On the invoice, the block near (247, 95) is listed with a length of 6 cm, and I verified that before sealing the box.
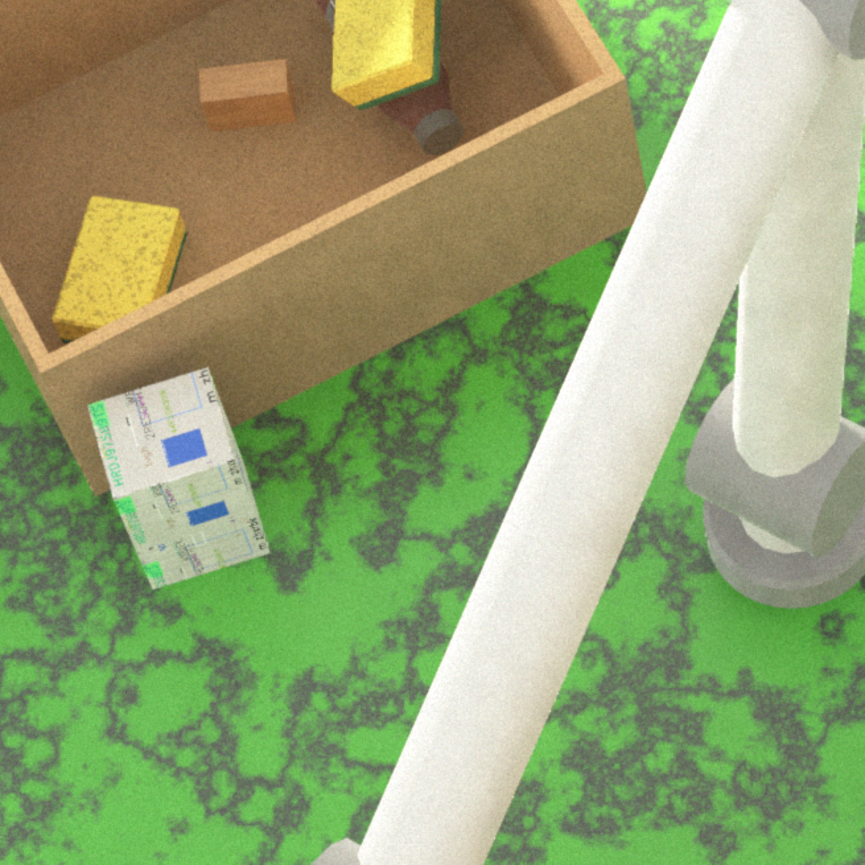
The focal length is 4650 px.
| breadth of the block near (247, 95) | 4 cm |
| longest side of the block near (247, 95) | 6 cm |
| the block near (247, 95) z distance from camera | 296 cm |
